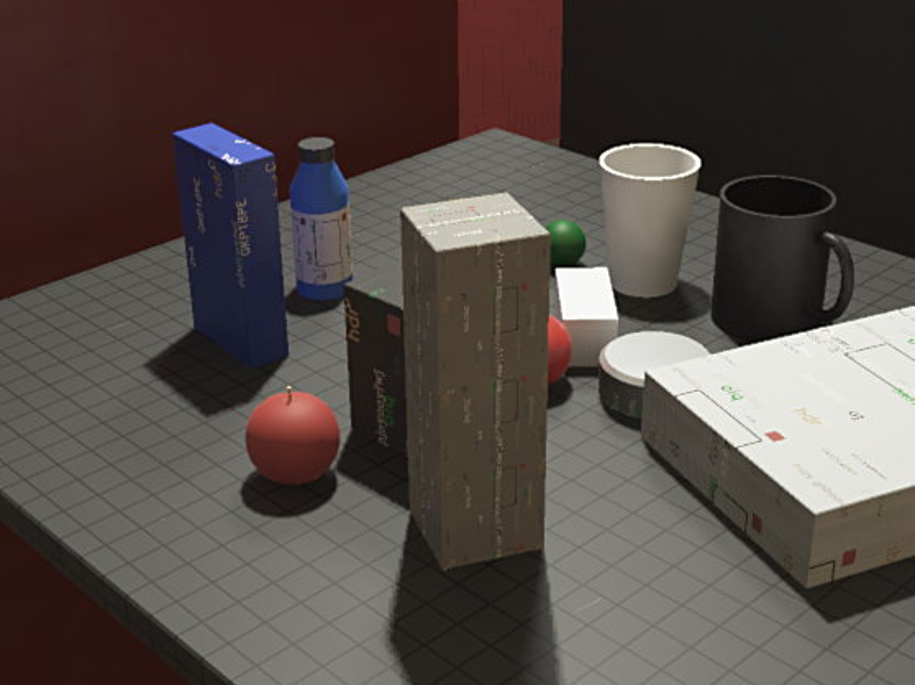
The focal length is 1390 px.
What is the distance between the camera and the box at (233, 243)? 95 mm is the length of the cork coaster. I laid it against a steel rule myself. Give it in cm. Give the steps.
Actual size ≈ 18.8 cm
Opposite edges: (221, 130), (247, 366)
Size in the image = √((247 − 221)² + (366 − 130)²) = 237 px
Distance = focal length × actual size / size in the image = 1390 × 18.8 / 237 = 110.3 cm
